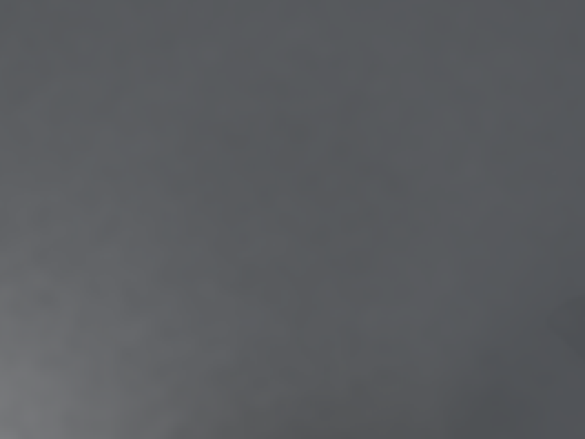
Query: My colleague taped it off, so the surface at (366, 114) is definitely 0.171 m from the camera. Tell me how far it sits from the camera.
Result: 0.171 m
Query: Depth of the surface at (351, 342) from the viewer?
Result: ~0.172 m
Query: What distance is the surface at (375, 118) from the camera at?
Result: ~0.171 m
